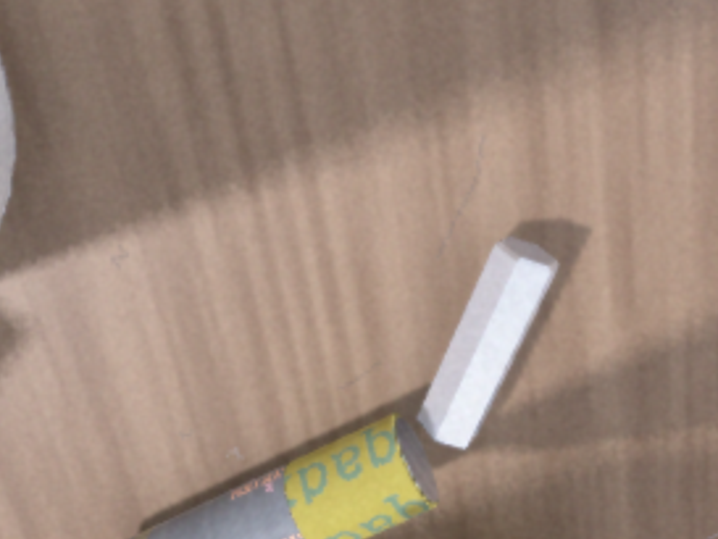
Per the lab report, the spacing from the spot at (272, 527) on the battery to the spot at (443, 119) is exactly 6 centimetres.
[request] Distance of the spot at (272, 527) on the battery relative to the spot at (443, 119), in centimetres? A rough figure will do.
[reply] 6 centimetres
